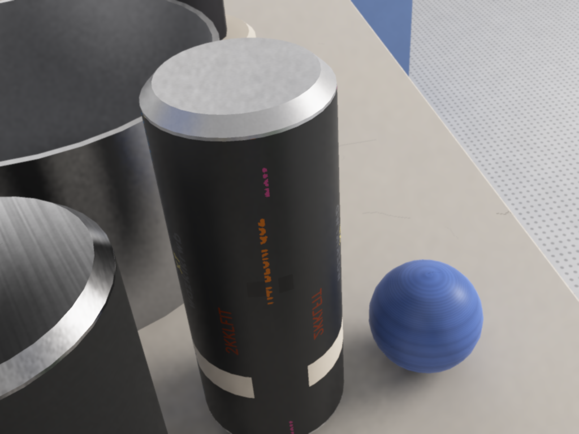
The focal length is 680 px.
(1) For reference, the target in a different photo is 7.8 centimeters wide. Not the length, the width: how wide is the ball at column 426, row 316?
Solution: 4.1 centimeters.
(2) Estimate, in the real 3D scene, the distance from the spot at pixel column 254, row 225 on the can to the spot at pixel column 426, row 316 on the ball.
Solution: 8.9 centimeters.
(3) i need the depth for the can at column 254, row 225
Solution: 17.8 centimeters.
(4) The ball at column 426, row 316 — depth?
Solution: 23.8 centimeters.
